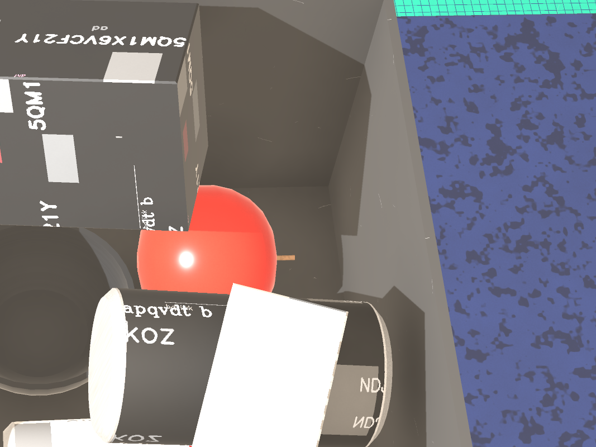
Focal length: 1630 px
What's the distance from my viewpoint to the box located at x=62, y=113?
26.9 inches.
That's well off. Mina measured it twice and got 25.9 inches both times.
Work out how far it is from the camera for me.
25.9 inches.
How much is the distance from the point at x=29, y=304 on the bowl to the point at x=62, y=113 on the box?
7 inches.
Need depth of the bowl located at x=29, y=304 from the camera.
31.9 inches.
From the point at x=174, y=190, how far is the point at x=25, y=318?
6.6 inches.
